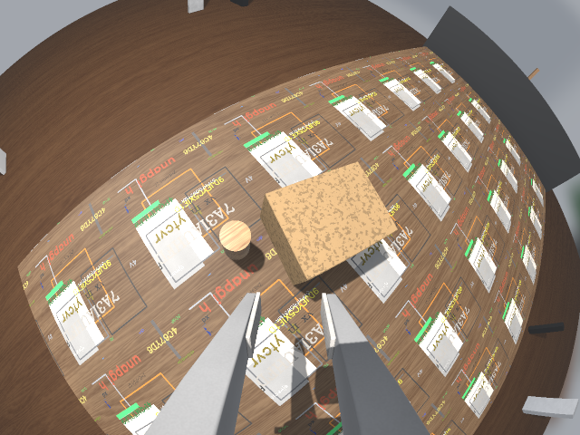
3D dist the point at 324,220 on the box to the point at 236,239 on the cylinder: 0.086 m
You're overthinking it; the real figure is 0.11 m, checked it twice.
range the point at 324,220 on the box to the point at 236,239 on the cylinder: 0.11 m
